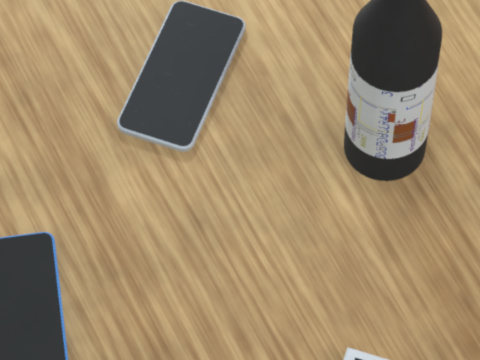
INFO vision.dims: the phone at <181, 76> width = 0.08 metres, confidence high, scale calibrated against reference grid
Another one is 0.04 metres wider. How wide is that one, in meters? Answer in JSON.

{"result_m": 0.12}

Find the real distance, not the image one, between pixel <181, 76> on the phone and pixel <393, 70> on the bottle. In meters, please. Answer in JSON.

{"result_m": 0.29}

